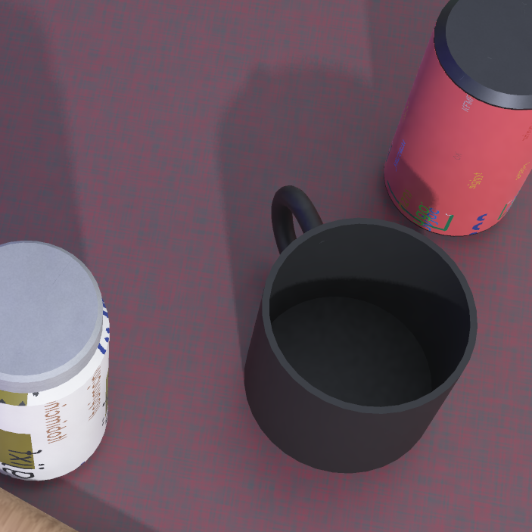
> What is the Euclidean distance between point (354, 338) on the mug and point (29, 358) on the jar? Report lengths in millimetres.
197
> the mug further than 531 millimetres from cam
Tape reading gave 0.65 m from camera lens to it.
Yes
